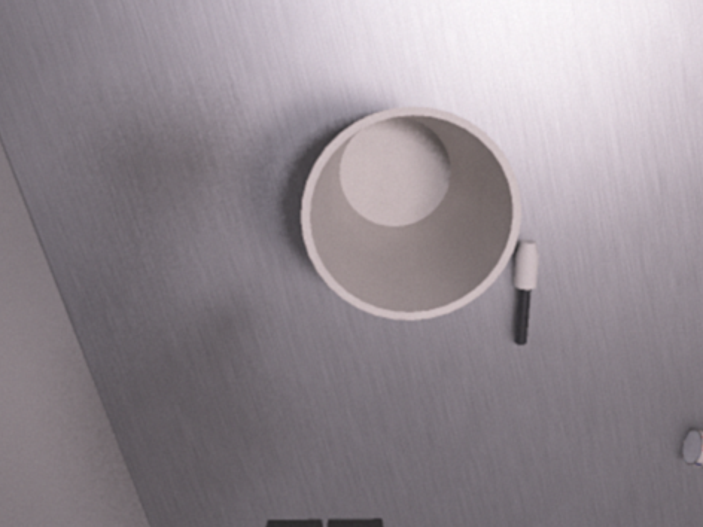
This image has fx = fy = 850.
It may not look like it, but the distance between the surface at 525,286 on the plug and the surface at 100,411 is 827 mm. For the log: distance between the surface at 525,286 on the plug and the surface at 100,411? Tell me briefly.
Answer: 827 mm
